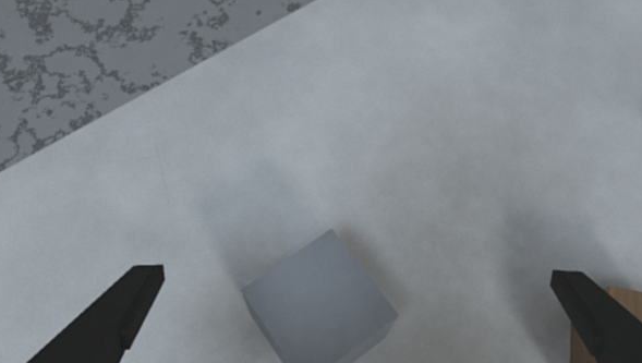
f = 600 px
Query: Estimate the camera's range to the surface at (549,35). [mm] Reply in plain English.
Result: The range from the camera to the surface at (549,35) is 296 millimetres.
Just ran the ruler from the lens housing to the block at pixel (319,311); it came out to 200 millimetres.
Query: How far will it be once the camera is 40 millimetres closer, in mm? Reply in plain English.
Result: That would be 160 millimetres.
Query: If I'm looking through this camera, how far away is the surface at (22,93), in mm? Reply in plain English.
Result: Seen from the camera, the surface at (22,93) lies at a depth of 1063 millimetres.
